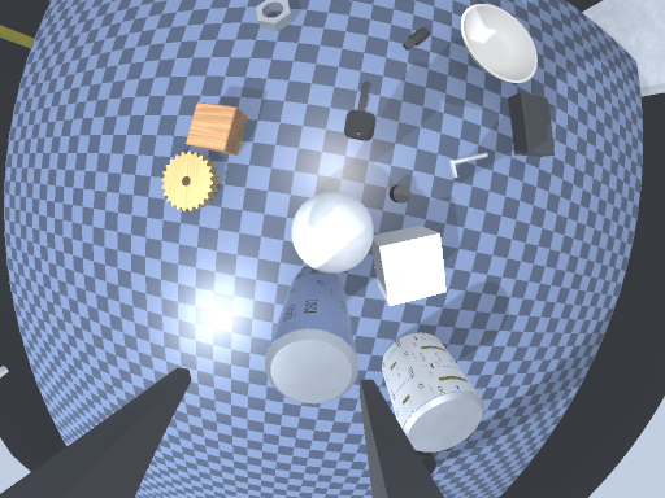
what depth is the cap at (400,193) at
Around 243 millimeters.
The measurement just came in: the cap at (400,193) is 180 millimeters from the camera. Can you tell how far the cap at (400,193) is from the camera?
180 millimeters.
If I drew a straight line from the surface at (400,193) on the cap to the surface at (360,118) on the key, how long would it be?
Around 58 millimeters.
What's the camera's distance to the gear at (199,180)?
Around 175 millimeters.
